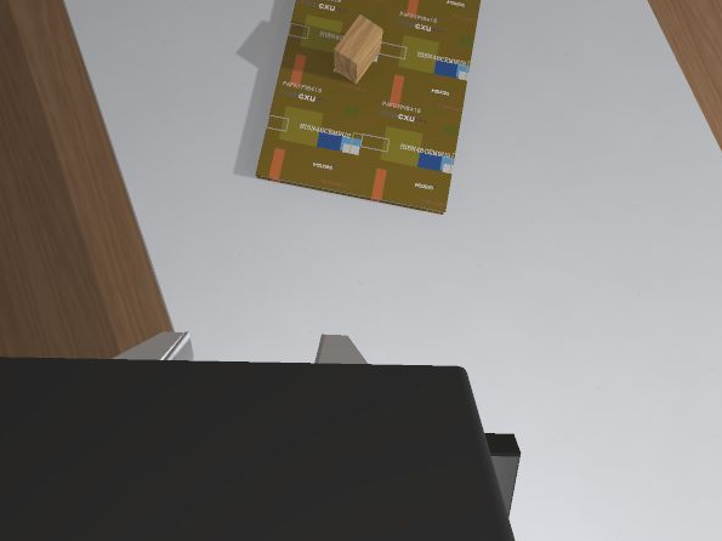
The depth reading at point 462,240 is 0.383 m.
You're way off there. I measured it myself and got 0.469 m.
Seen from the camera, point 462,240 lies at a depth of 0.469 m.
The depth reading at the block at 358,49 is 0.439 m.
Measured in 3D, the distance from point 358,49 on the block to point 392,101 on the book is 0.063 m.
